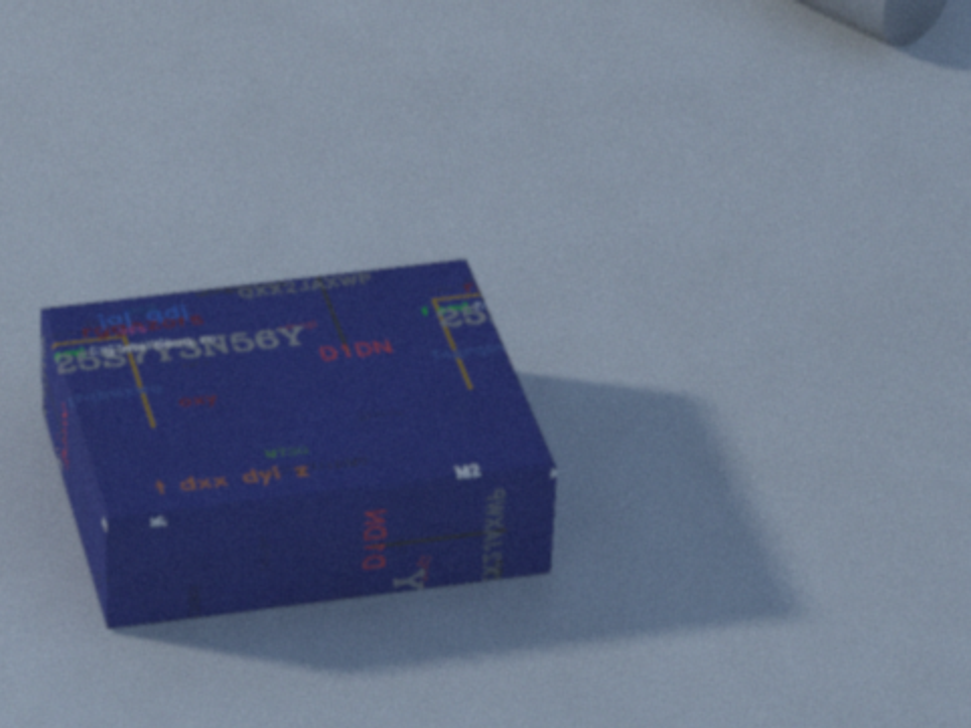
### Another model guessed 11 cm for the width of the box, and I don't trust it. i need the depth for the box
89.8 cm from the camera.

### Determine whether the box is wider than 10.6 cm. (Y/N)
N.

